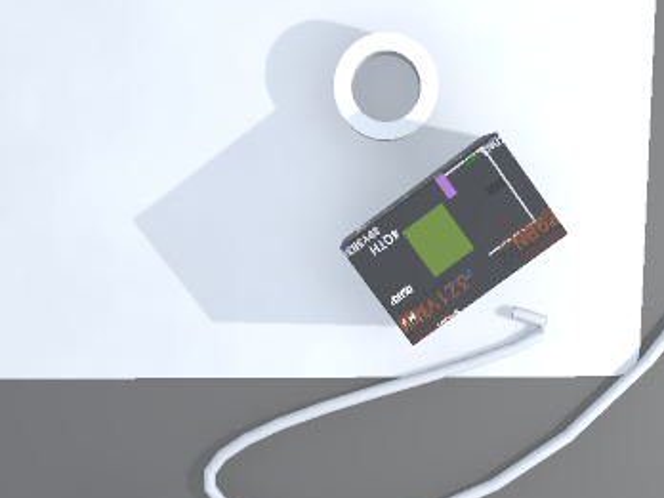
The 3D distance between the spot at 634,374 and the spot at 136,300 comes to 0.25 m.
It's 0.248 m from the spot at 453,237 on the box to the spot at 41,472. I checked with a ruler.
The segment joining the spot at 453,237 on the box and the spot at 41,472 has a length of 0.248 m.
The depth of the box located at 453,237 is 0.4 m.
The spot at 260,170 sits 0.455 m from the camera.
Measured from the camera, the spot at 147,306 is 0.463 m away.
